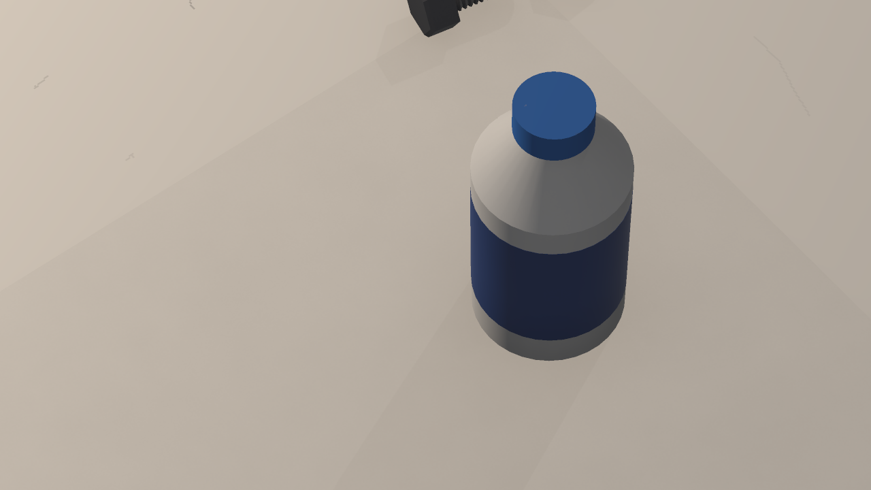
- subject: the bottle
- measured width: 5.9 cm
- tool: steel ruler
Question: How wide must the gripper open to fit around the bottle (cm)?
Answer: 5.9 cm.

